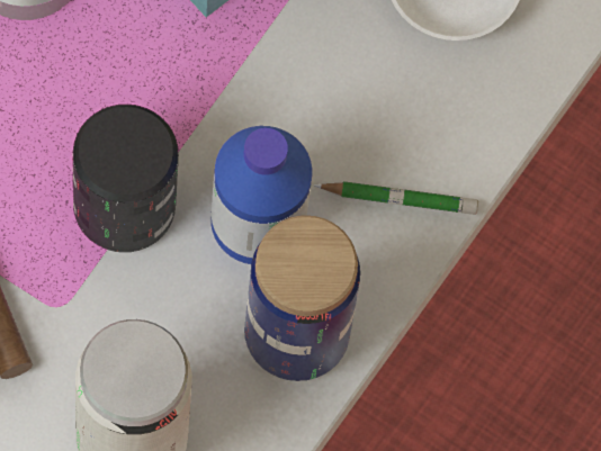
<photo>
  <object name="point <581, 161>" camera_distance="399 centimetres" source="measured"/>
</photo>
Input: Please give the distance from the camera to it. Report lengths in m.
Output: 3.99 meters.
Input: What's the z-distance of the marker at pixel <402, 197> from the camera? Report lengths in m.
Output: About 3.08 meters.
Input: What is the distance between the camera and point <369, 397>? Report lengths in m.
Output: About 3.9 meters.
